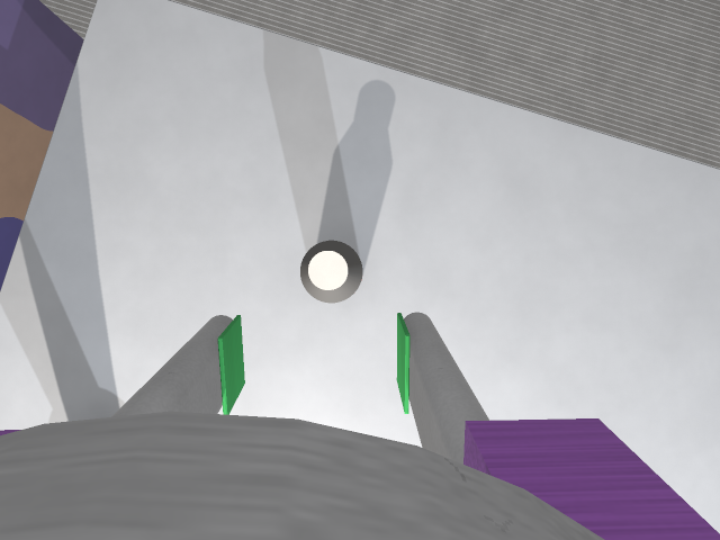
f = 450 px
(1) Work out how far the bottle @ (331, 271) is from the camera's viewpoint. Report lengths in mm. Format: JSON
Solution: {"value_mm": 336}
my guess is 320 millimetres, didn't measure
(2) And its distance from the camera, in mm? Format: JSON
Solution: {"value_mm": 336}
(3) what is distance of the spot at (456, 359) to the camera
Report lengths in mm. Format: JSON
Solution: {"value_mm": 466}
